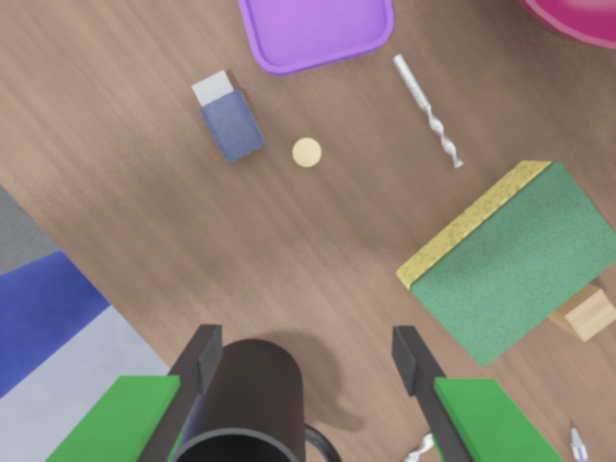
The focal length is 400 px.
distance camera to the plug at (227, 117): 9.4 in
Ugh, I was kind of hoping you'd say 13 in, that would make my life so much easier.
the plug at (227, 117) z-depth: 9.4 in
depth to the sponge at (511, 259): 9.5 in
